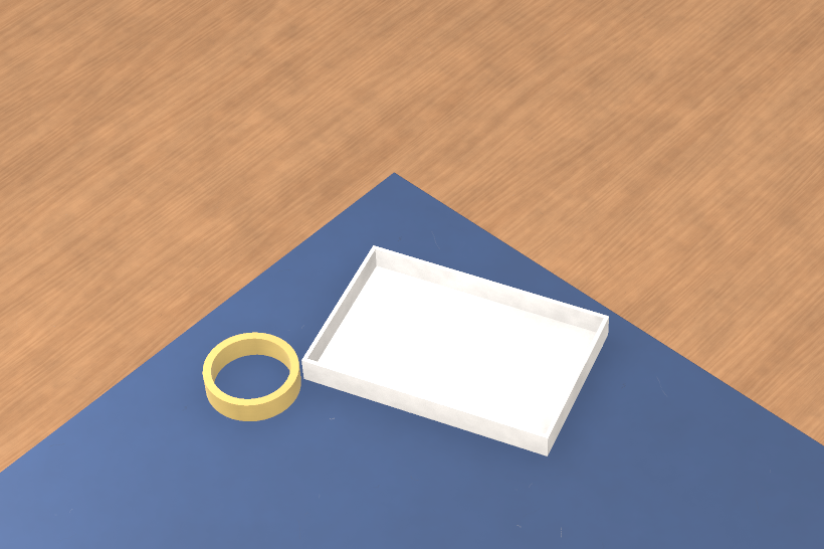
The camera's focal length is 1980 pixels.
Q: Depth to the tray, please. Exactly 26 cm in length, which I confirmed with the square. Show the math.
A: Real size ≈ 26.0 cm (as stated)
Opposite edges: (335, 308), (581, 387)
Size in pixels = √((581 - 335)² + (387 - 308)²) = 258 px
Depth = focal length · real size / size in pixels = 1980 · 26.0 / 258 = 199.5 cm
